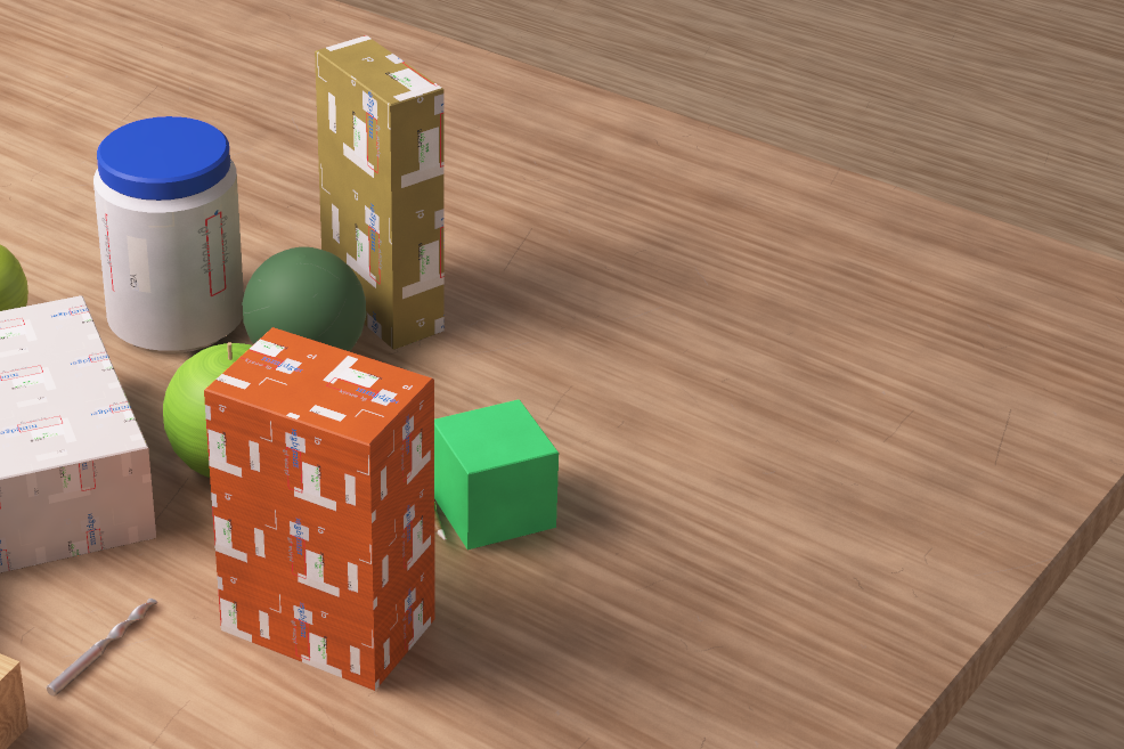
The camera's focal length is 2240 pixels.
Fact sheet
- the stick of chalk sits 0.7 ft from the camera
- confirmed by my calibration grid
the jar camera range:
4.3 ft
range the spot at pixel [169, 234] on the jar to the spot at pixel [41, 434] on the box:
0.6 ft
